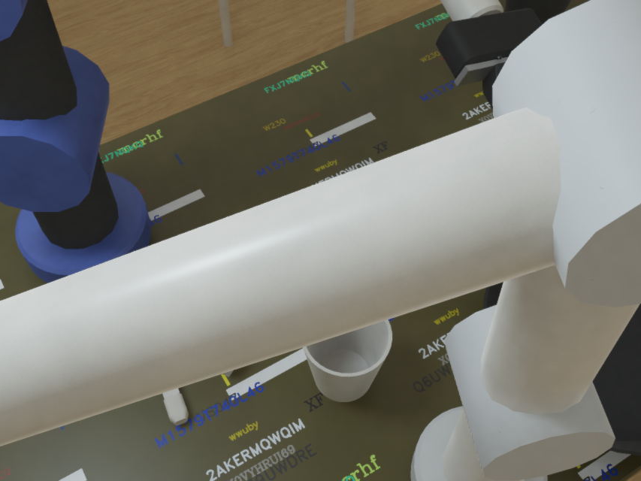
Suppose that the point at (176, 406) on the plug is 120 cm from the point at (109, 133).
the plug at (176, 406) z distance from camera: 49 cm.
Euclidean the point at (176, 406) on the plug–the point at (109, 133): 120 cm.
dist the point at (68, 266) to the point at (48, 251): 2 cm.
